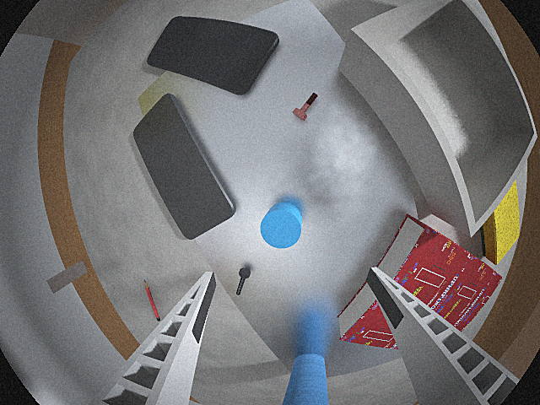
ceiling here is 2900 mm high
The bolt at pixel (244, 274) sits 183 mm from the camera.
